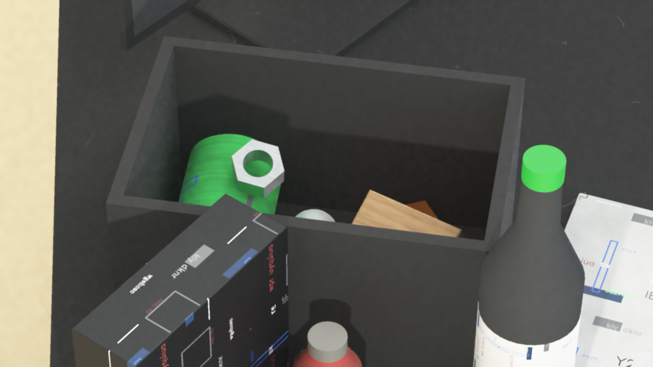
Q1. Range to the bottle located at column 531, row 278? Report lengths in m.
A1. 1.57 metres

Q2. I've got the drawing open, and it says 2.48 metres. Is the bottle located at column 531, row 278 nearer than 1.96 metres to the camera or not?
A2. no

